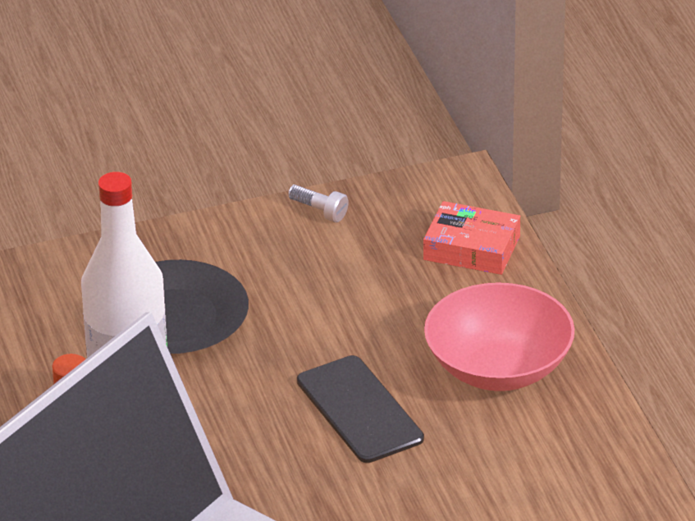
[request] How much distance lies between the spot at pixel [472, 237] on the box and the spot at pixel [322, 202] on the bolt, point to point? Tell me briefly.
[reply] Somewhere around 17 cm.
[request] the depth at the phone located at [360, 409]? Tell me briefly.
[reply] 343 cm from the camera.
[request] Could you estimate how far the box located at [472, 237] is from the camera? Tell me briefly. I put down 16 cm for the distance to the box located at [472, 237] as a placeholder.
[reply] The box located at [472, 237] sits about 360 cm away.
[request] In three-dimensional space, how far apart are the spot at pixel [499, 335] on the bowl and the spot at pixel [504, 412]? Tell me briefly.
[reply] 11 cm
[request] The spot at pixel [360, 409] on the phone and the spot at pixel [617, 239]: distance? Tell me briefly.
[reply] I'd say 146 cm.
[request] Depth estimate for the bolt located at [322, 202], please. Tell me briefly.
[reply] The depth is 367 cm.
